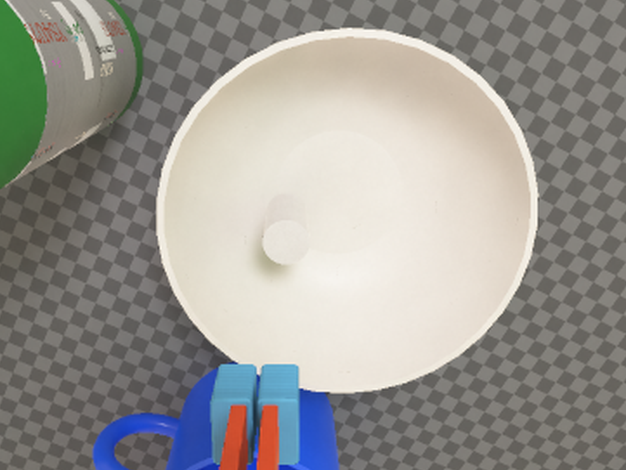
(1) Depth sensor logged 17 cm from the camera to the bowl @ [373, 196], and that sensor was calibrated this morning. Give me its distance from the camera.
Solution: 17 cm
